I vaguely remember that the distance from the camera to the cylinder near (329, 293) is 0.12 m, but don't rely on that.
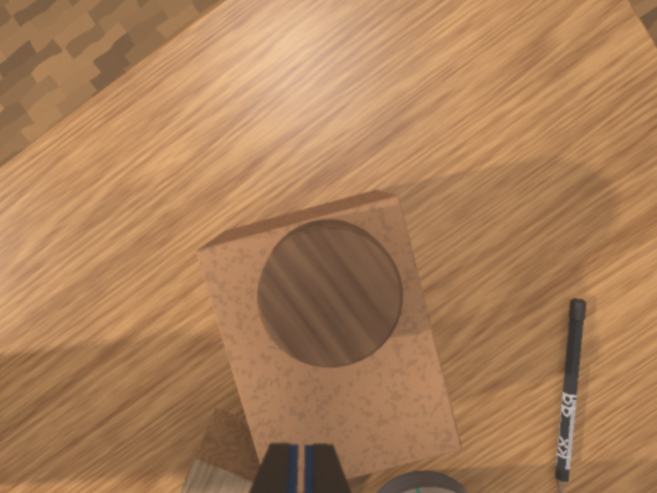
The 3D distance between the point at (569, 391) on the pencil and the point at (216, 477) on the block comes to 0.182 m.
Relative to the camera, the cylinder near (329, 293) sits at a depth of 0.17 m.
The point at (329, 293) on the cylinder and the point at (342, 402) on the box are 0.055 m apart.
